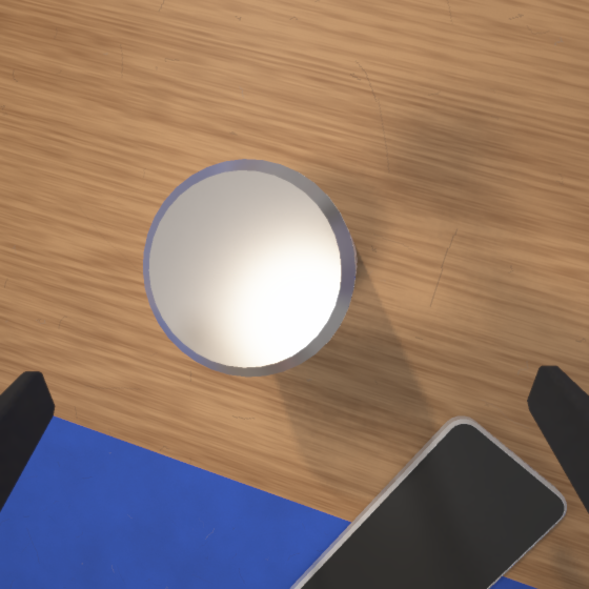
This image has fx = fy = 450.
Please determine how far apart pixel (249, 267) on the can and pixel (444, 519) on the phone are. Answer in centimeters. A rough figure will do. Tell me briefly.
Somewhere around 20cm.
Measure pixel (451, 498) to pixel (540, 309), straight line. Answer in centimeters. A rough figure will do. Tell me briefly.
Straight line: 11cm.
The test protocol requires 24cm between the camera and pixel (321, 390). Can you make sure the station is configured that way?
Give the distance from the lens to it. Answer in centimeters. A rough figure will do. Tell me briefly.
Roughly 26cm from the viewpoint.
